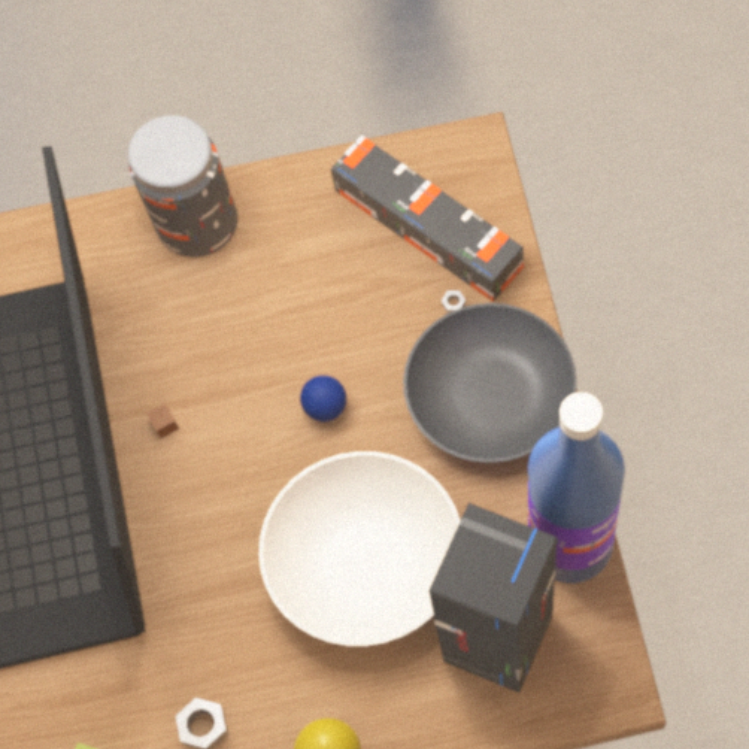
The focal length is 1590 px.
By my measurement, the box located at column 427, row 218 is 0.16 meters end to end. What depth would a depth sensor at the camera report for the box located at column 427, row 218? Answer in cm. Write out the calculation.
Actual size ≈ 16.0 cm (from the question)
Opposite edges: (341, 158), (514, 278)
Apparent size = √((514 - 341)² + (278 - 158)²) = 211 px
Distance from the camera = focal length × actual size / apparent size = 1590 × 16.0 / 211 = 120.6 cm
